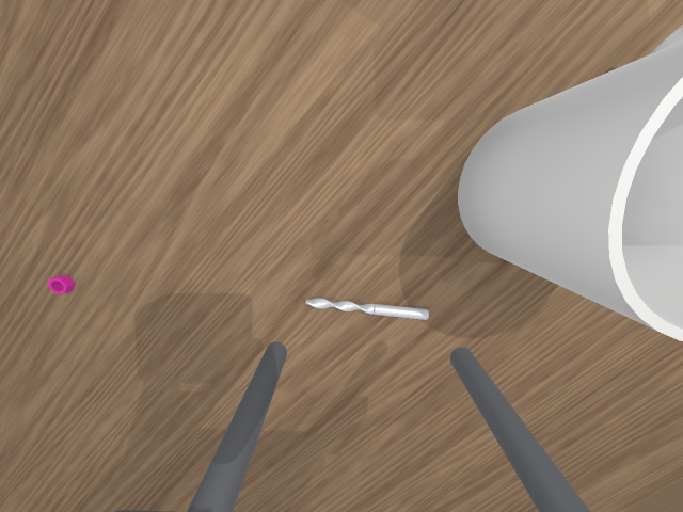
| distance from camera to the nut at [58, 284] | 150 millimetres |
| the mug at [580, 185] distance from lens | 66 millimetres |
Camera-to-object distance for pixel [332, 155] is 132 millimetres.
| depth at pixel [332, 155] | 132 millimetres |
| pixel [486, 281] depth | 150 millimetres |
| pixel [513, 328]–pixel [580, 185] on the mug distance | 119 millimetres |
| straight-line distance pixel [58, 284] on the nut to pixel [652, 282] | 285 millimetres |
